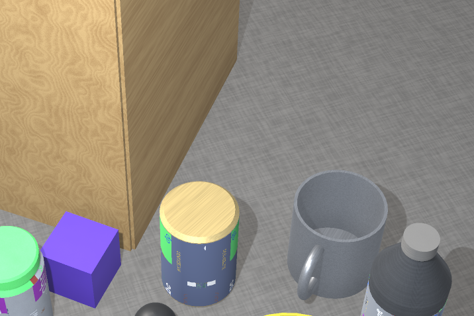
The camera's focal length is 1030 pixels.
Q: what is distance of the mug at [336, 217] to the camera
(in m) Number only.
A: 1.062
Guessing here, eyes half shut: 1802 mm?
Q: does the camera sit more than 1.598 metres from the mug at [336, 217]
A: No.
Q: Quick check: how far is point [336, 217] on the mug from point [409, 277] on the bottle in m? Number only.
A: 0.206
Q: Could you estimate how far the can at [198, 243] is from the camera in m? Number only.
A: 0.933
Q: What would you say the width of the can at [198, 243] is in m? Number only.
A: 0.072
